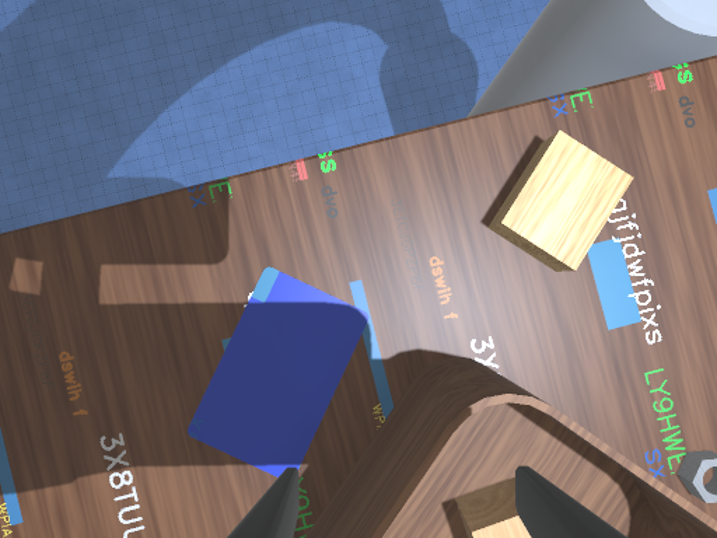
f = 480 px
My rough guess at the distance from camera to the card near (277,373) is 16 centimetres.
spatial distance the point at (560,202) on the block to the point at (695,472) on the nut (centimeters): 13.7
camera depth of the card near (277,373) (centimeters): 22
